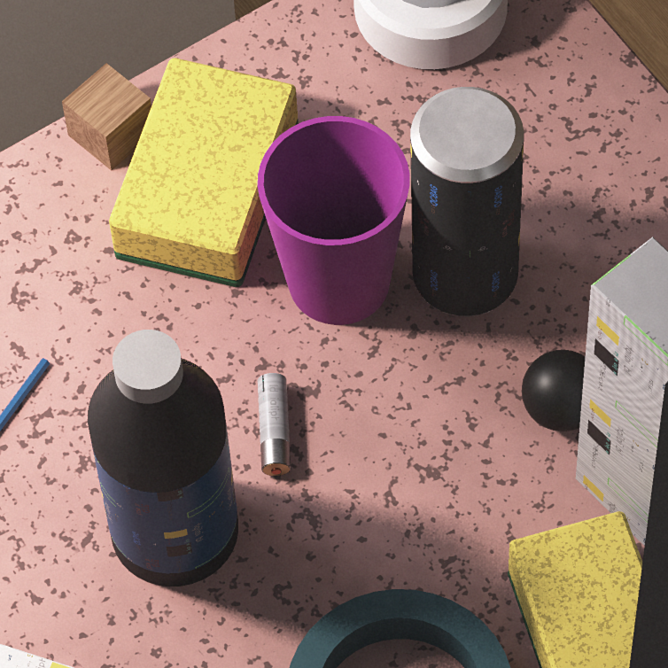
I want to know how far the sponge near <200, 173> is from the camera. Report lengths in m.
1.61
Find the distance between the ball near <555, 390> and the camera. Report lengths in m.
1.54
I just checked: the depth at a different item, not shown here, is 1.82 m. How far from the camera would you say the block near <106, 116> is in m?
1.63
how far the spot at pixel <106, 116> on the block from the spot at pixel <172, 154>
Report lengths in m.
0.04
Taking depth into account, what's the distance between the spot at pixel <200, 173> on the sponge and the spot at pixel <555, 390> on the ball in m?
0.21
